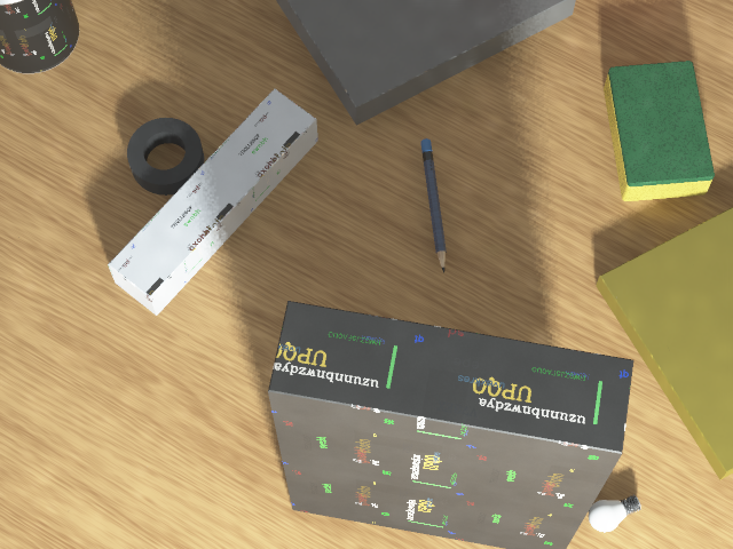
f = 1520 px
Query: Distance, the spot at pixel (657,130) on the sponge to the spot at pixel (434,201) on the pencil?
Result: 17.6 cm
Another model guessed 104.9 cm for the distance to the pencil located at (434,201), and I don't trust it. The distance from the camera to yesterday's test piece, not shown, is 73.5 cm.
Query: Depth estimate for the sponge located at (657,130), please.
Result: 114.2 cm
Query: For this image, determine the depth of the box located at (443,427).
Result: 81.1 cm
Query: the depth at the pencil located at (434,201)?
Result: 114.9 cm
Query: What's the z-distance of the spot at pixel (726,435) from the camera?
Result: 106.6 cm
